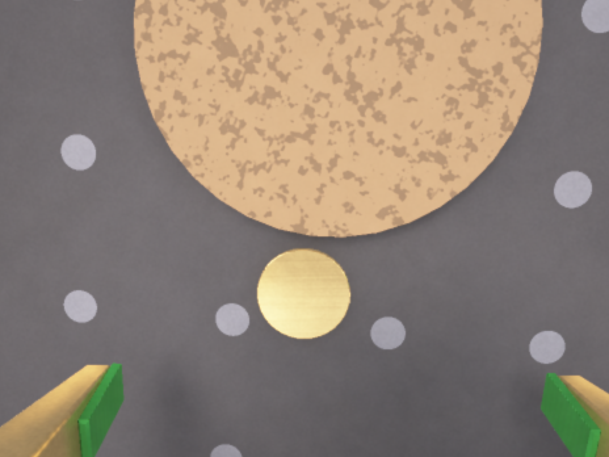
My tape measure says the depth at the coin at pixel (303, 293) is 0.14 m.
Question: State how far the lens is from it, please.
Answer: 0.14 m

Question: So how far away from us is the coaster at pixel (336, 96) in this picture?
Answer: 0.128 m

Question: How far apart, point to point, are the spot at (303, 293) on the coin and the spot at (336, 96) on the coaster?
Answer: 0.048 m

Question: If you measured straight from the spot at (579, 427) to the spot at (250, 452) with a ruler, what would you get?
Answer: 0.085 m

